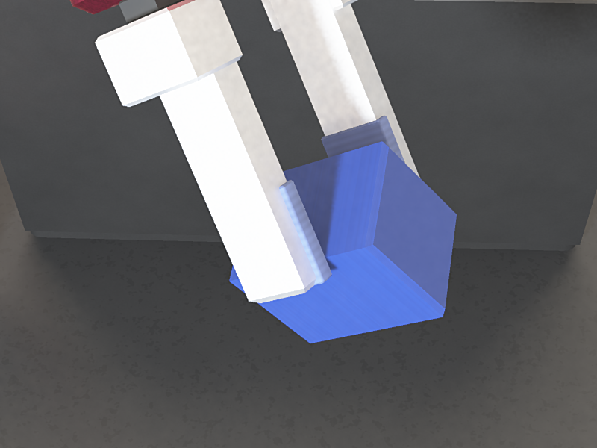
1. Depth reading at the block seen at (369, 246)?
Its depth is about 33.7 centimetres.
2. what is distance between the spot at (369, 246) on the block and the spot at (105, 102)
The distance is about 39.7 centimetres.
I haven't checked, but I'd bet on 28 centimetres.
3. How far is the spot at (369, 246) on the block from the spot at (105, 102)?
About 39.7 centimetres, straight-line.
